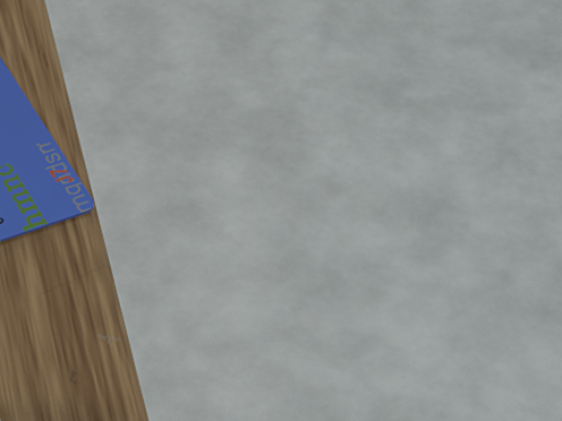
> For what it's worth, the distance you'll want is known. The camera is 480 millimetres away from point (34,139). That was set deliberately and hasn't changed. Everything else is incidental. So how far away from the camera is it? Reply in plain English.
The depth of point (34,139) is 480 millimetres.
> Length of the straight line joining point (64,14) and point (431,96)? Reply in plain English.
Measured point to point, point (64,14) and point (431,96) are 339 millimetres apart.
